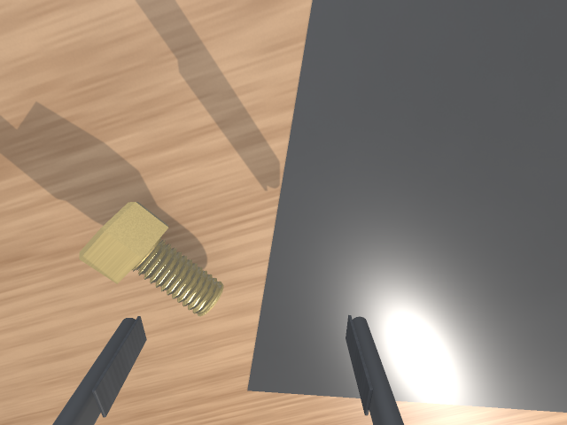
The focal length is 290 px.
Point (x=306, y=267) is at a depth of 0.159 m.
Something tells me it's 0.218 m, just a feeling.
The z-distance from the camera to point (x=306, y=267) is 0.159 m.
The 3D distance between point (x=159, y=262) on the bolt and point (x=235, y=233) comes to 0.038 m.
